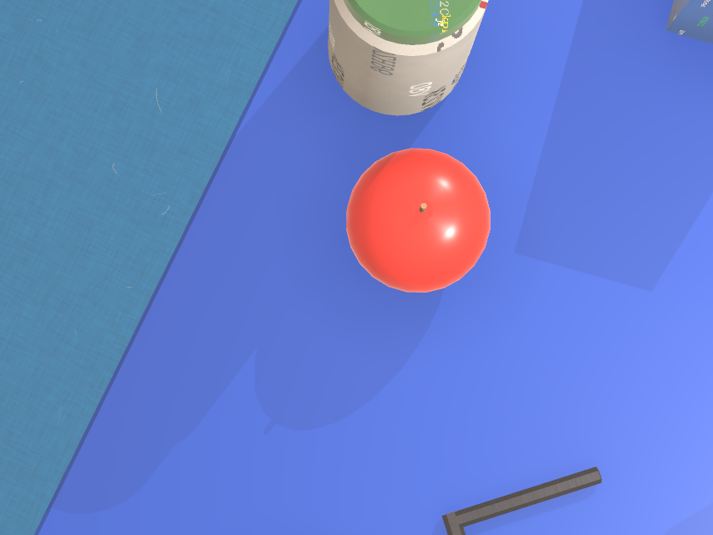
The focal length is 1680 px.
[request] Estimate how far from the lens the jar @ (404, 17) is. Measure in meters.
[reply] around 0.65 metres
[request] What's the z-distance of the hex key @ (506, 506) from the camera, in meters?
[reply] around 0.75 metres
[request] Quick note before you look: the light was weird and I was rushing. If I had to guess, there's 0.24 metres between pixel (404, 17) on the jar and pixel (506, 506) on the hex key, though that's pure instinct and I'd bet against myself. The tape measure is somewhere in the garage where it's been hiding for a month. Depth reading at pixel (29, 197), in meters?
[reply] around 1.57 metres
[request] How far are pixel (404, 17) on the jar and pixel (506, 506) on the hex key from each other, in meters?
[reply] around 0.23 metres
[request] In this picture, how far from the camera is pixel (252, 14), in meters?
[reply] around 1.6 metres
